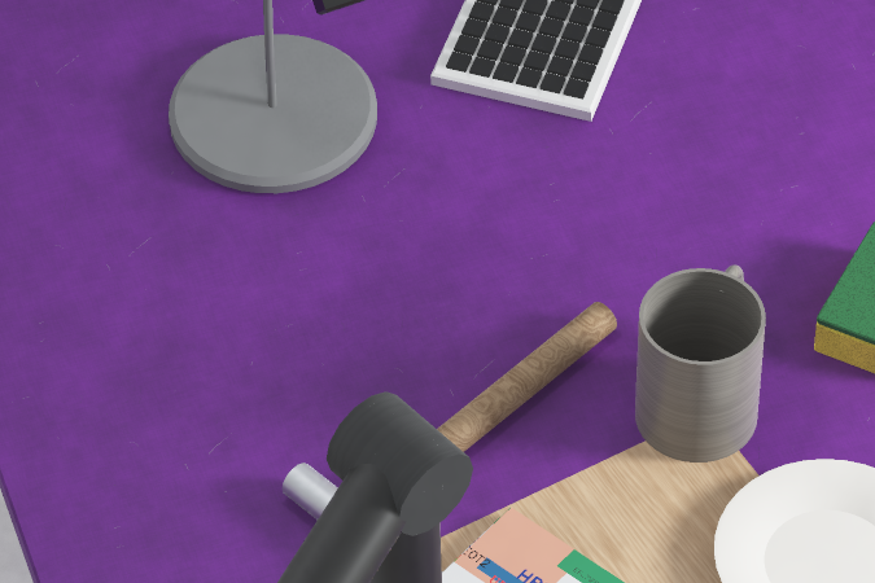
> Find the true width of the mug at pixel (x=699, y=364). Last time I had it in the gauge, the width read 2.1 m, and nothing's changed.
Roughly 0.09 m. The 2.1 m figure must have the wrong number or unit.
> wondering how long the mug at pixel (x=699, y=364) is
0.14 m
